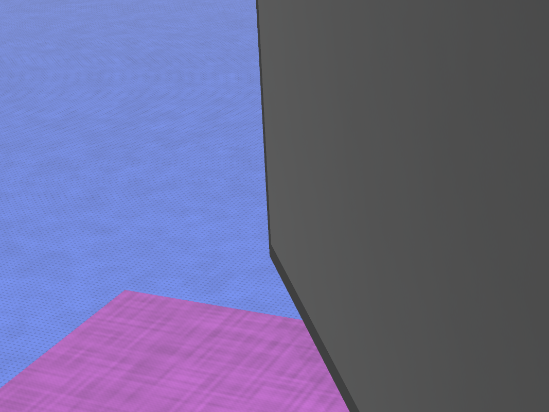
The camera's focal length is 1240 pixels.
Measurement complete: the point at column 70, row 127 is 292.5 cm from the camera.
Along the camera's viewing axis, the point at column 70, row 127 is 292.5 cm out.
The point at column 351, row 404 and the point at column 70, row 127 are 253.3 cm apart.
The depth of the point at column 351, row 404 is 45.7 cm.
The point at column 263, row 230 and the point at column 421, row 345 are 194.1 cm apart.
